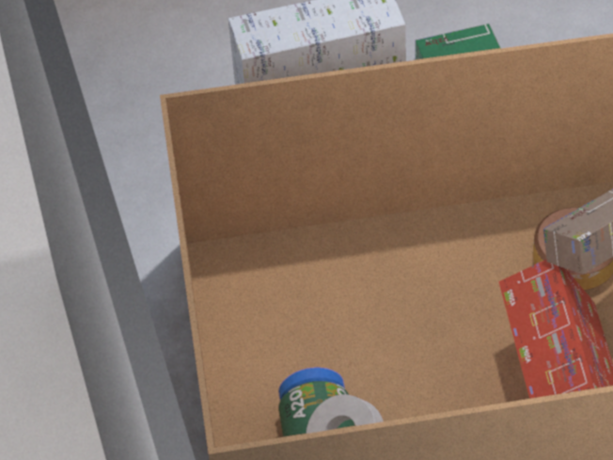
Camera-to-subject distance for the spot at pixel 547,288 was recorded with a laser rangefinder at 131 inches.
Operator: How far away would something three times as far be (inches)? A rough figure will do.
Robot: 393
